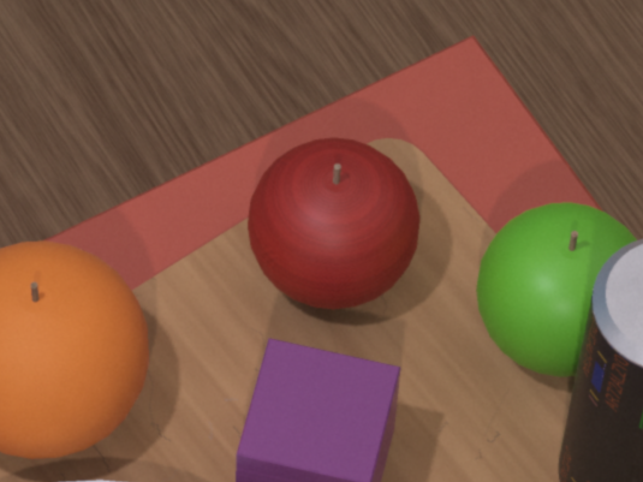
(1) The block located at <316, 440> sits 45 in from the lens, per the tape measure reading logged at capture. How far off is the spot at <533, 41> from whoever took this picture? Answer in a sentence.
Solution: It's 83.2 in away.
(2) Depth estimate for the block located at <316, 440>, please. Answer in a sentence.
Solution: It's 45 in away.
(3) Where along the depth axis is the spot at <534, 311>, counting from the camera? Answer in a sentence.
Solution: That's 46.1 in.
